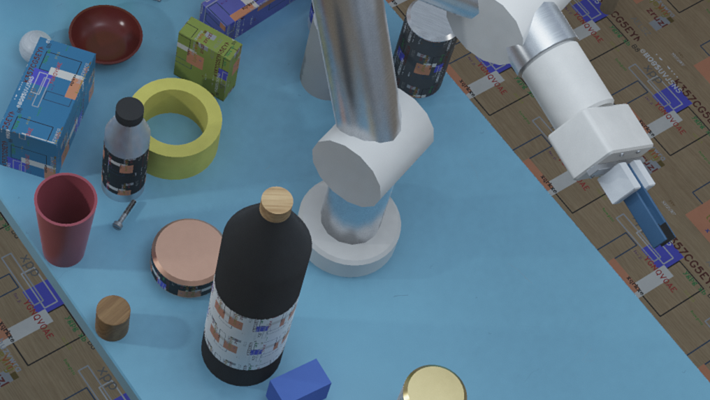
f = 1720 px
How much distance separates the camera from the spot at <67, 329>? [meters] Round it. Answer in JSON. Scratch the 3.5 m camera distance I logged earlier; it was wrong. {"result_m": 2.8}
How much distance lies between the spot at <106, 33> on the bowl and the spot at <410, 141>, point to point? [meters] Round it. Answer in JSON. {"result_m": 0.5}
